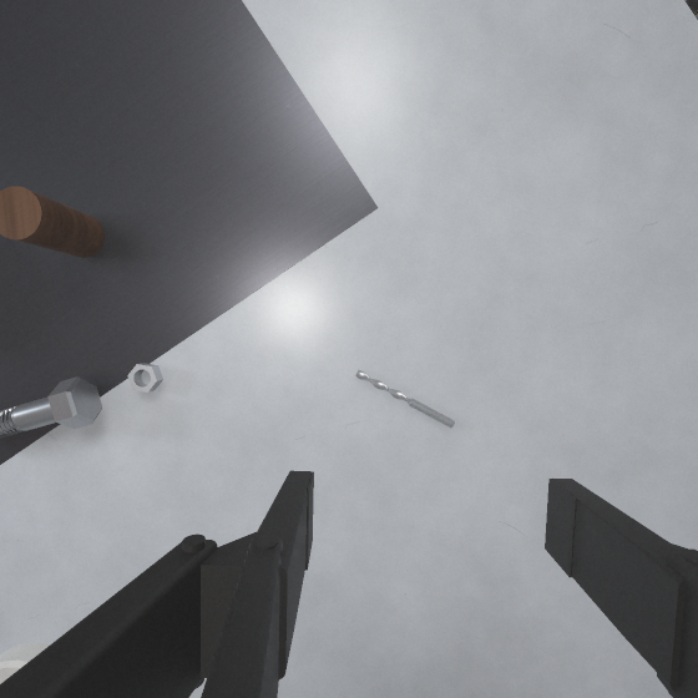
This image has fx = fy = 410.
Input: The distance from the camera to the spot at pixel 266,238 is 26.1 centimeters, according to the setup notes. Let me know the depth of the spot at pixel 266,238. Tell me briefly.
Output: It's 26.1 centimeters away.
